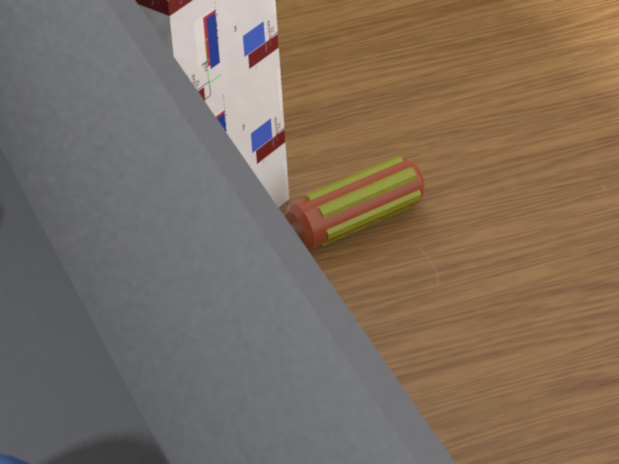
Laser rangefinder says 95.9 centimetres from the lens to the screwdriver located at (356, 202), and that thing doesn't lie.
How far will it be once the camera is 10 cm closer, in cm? It works out to 85.9 cm.
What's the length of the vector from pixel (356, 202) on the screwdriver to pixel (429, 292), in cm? Straight line: 5.7 cm.
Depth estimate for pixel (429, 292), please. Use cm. It's 93.7 cm away.
